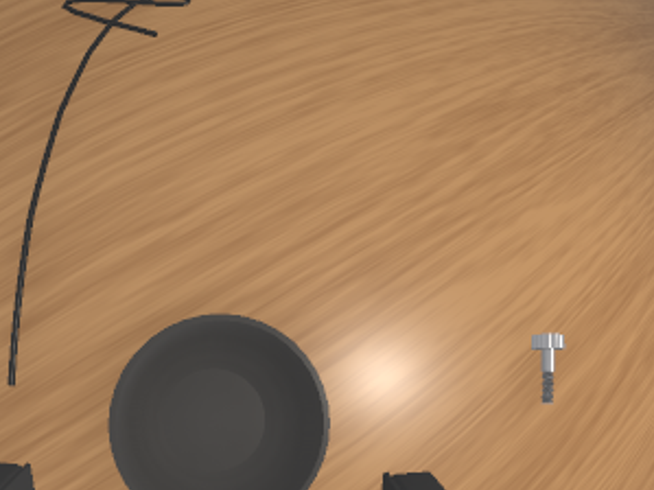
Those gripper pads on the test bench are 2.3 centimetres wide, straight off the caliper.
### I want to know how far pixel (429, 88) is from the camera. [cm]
That's 32.6 centimetres.

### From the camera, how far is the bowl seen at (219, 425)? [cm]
21.2 centimetres from the camera.

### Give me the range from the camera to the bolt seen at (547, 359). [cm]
Looks like 28.5 centimetres.

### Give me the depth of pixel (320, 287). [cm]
Approximately 25.4 centimetres.

